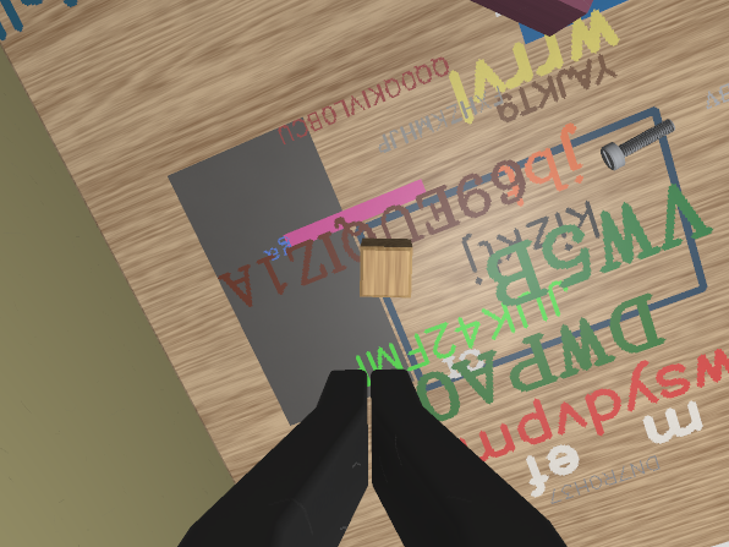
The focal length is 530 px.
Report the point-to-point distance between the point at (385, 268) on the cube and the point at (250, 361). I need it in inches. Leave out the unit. 3.4
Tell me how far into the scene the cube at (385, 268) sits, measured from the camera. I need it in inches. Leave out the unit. 8.7
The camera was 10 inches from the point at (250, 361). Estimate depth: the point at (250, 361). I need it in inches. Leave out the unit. 10
